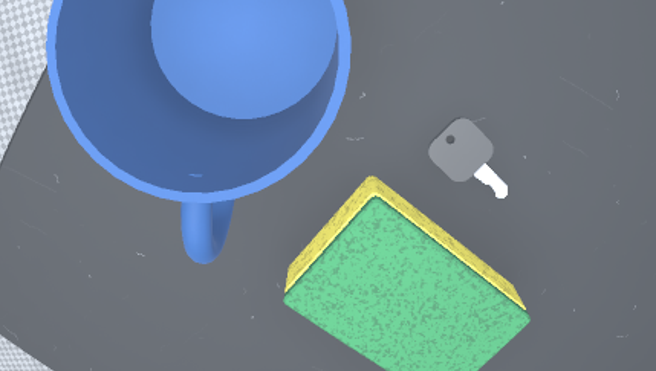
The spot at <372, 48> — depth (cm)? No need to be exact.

The depth is 23 cm.

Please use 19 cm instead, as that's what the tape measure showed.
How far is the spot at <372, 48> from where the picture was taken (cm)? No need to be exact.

According to the information above, 19 cm.

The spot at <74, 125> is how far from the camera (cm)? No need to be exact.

12 cm.

